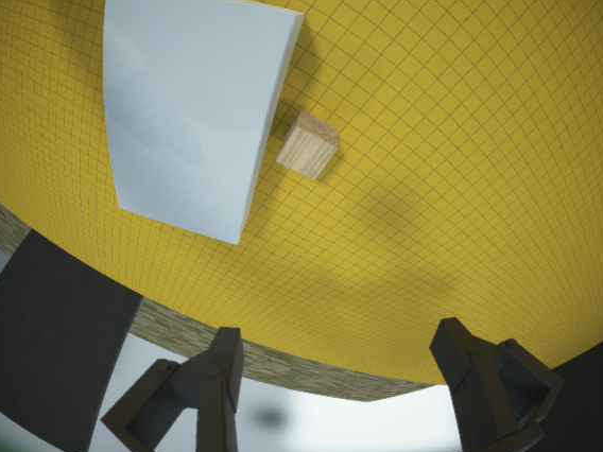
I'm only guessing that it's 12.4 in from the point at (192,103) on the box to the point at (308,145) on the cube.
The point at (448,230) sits 7.9 in from the camera.
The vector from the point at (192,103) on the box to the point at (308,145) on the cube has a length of 2.4 in.
